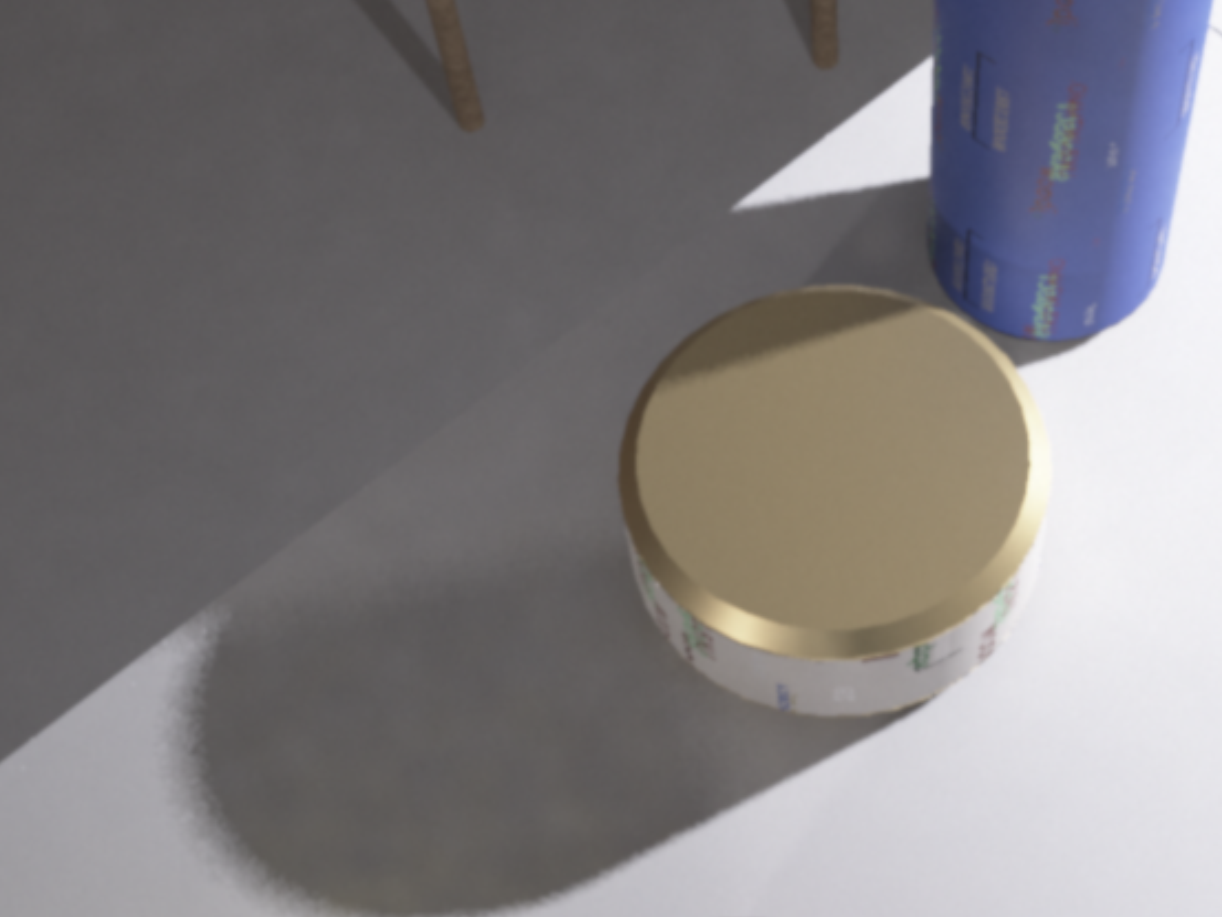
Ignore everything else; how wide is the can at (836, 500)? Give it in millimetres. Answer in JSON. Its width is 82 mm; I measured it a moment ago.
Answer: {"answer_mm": 82}
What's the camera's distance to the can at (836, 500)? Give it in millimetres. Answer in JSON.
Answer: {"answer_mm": 423}
